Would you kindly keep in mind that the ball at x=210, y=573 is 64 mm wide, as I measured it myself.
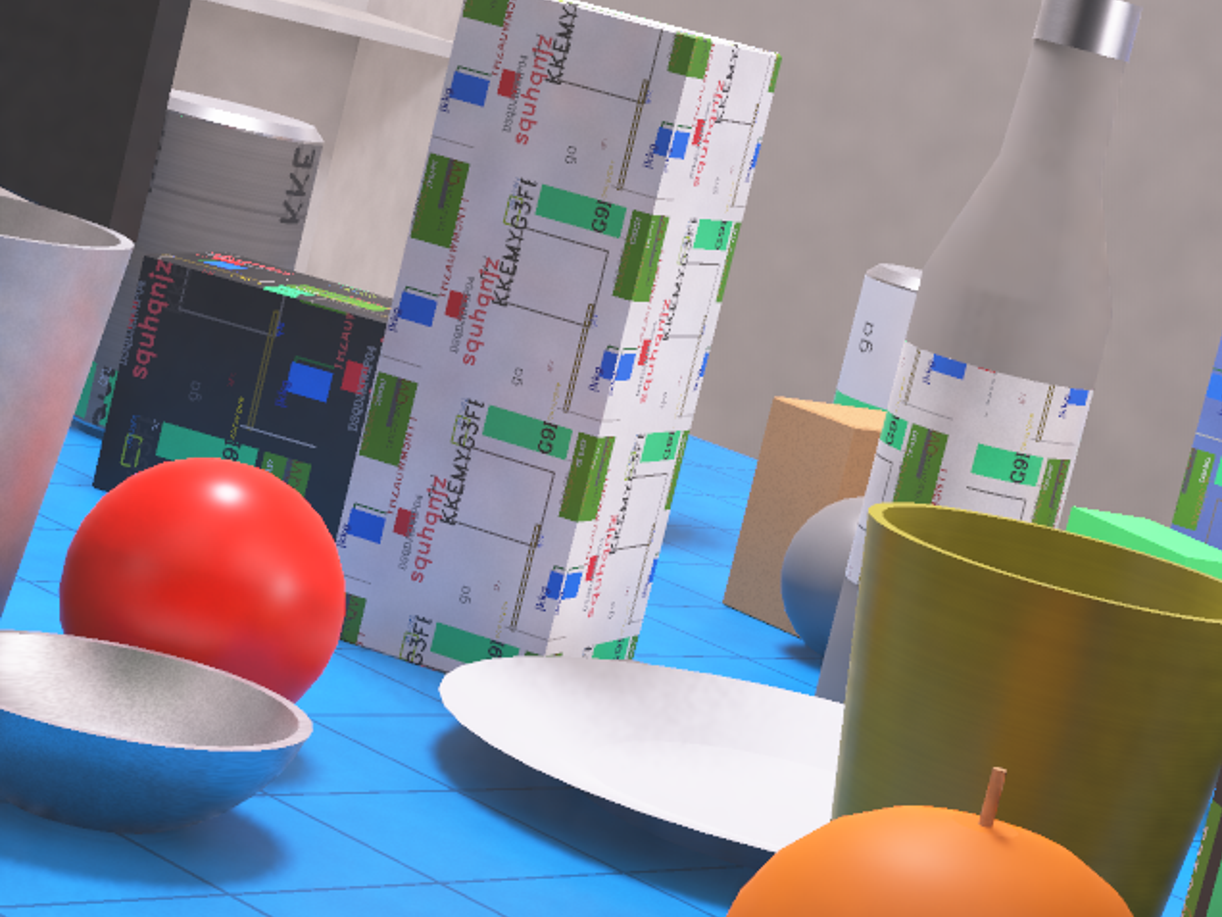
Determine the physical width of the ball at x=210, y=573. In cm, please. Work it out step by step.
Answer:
True span ≈ 6.4 cm, as given
So the width is 6.4 cm.
